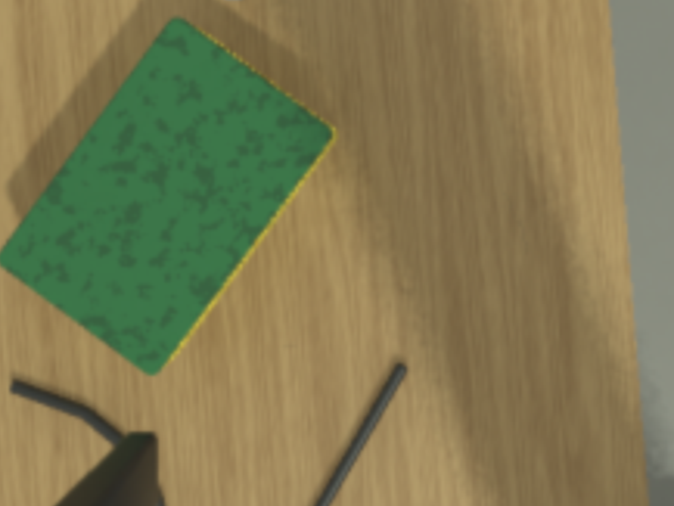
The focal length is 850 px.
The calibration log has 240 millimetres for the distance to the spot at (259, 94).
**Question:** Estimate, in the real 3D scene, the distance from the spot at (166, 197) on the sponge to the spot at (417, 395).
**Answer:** approximately 101 millimetres

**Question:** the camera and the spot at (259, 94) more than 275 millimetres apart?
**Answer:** no

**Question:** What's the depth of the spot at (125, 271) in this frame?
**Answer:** approximately 249 millimetres

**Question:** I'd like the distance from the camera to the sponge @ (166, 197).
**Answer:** approximately 246 millimetres

